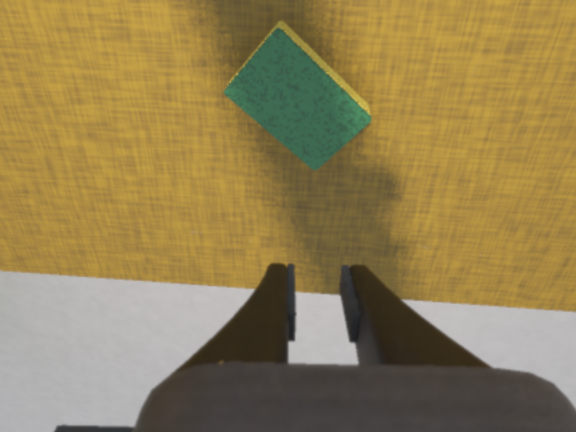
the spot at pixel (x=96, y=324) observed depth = 1957 mm.
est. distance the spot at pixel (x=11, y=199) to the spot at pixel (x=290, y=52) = 383 mm.
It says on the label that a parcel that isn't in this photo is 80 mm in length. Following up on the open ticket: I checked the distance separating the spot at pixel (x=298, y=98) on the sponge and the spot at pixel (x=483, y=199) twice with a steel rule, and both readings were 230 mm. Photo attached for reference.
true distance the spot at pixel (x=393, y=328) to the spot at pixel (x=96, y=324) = 2128 mm.
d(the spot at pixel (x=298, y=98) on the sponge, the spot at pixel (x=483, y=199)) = 230 mm.
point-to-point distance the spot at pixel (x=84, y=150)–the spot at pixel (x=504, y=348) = 1911 mm.
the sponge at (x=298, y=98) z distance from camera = 357 mm.
